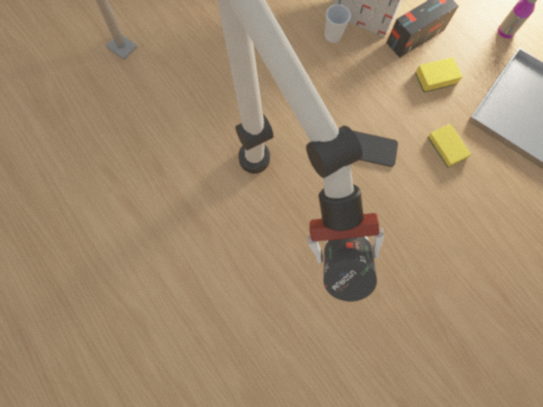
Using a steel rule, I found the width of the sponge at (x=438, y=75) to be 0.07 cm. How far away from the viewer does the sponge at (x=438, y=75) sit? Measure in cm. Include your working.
0.07 cm can't be right, so I'll go by the picture.
Physical size ≈ 7.5 cm
Opposite edges: (435, 61), (442, 87)
Size in pixels = sqrt((442 - 435)^2 + (87 - 61)^2) = 27 px
Focal length ≈ 450 px
Distance = focal length * physical size / size in pixels = 450 * 7.5 / 27 = 125.0 cm
